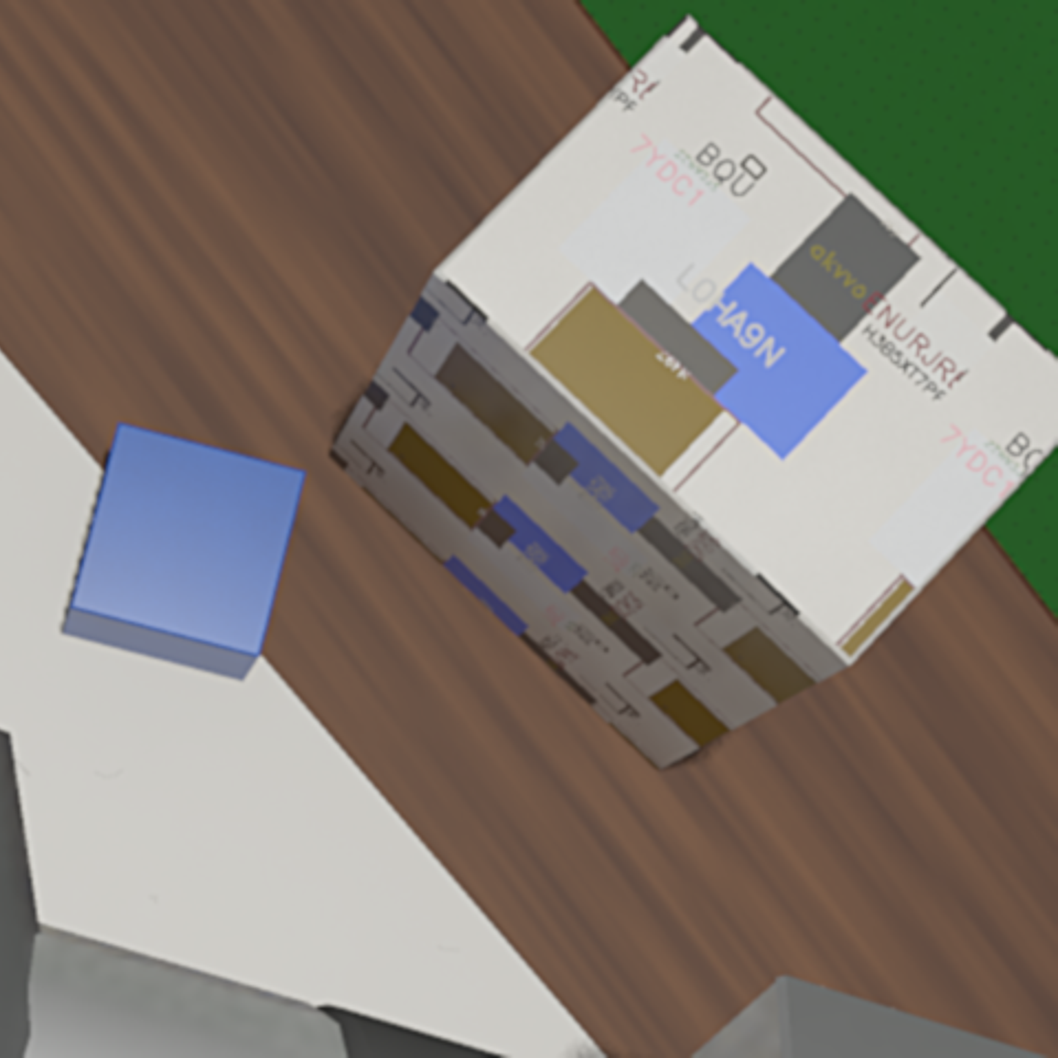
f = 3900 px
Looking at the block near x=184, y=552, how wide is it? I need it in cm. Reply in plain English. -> Around 3.8 cm across.
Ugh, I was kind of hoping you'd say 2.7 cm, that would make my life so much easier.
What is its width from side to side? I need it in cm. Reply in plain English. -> Approximately 3.8 cm.
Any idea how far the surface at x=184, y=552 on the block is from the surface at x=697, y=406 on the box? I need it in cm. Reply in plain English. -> Estimated: 15.1 cm.
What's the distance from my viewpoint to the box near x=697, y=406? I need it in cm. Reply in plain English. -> 65.3 cm or so.
